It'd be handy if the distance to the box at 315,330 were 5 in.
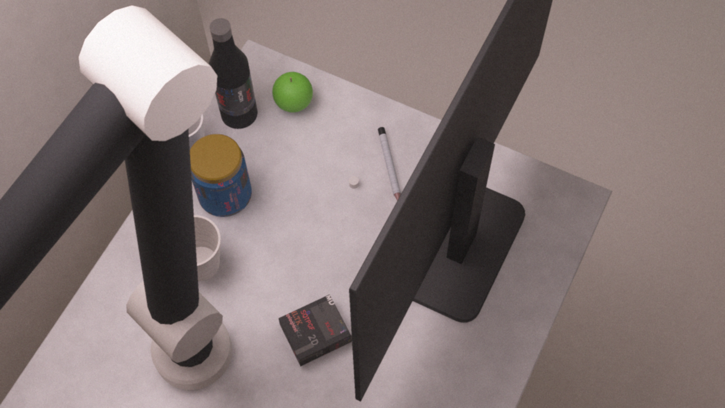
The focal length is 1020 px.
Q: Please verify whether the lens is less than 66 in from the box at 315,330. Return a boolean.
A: True
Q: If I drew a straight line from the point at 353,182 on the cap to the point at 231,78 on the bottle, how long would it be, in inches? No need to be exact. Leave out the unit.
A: 10
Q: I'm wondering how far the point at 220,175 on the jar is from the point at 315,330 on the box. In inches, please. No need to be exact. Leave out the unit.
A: 10
